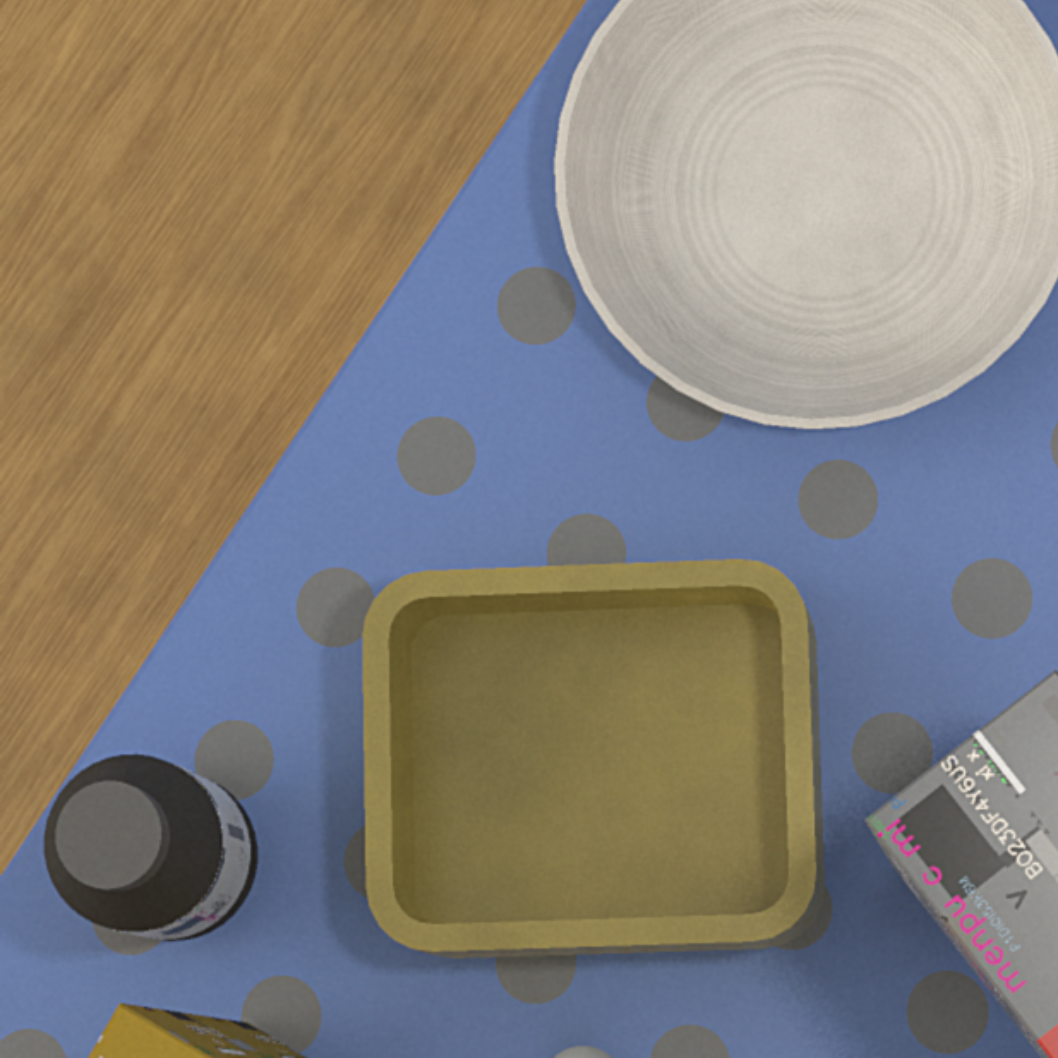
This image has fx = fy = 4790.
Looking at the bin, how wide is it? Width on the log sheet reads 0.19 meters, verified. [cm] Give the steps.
Physical size ≈ 19.0 cm (from the question)
No estimate is needed, so the answer is 19.0 cm.
